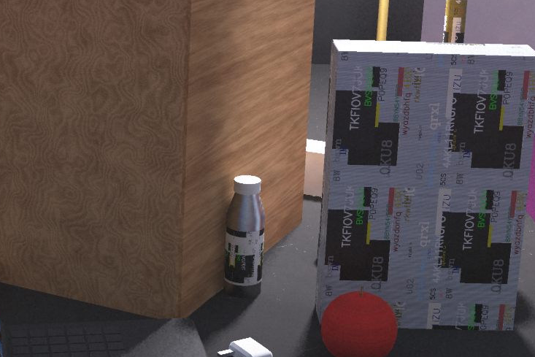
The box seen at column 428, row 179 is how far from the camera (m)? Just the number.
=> 1.4
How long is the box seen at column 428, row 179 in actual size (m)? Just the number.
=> 0.31
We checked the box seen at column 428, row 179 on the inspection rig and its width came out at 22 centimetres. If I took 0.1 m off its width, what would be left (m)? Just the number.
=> 0.12
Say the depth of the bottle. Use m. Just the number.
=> 1.52
